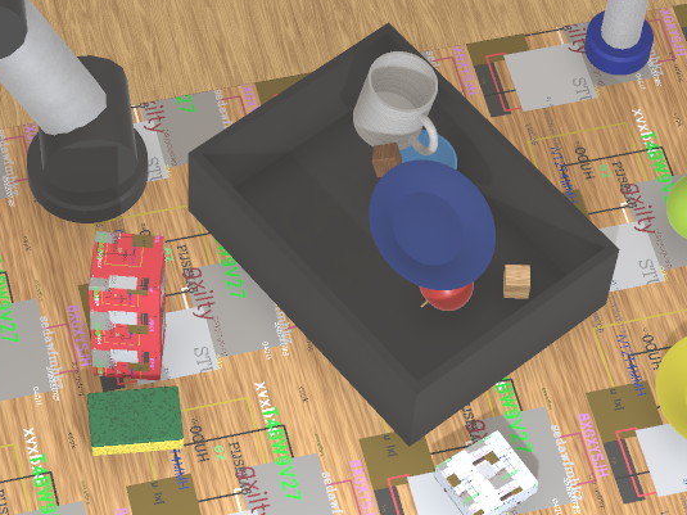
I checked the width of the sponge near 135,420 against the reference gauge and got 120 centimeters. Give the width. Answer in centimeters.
About 7 centimeters, going by the photo. Is 120 centimeters a typo?
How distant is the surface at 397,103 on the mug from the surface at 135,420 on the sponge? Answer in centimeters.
About 49 centimeters.
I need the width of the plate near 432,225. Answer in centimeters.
About 16 centimeters.
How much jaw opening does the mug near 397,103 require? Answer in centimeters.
About 9 centimeters.
